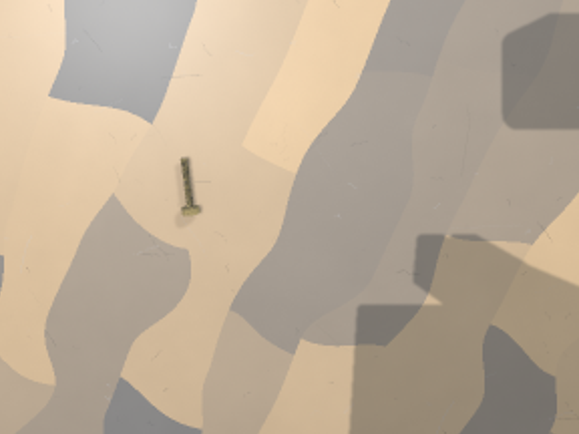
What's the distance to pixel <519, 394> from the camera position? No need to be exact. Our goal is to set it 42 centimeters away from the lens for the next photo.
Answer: 41 centimeters.
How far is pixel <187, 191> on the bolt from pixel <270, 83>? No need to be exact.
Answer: 7 centimeters.
